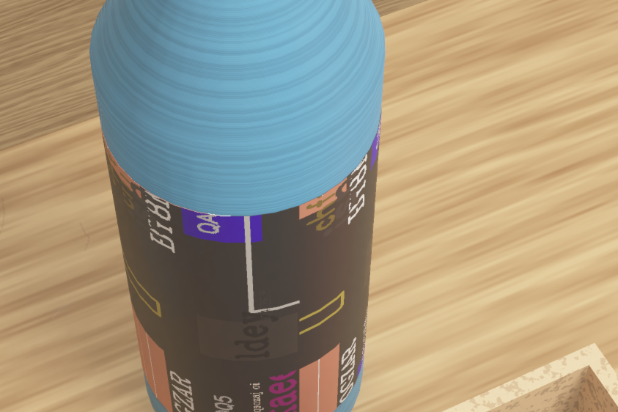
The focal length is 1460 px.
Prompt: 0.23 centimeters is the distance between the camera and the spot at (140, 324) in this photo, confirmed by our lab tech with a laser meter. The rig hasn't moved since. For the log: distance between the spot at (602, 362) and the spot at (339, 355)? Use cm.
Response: 10.4 centimeters

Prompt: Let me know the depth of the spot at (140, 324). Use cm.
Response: That 0.23 centimeters doesn't fit this picture. I'd estimate 40.8 centimeters.

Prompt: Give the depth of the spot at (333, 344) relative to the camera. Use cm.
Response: 40 centimeters

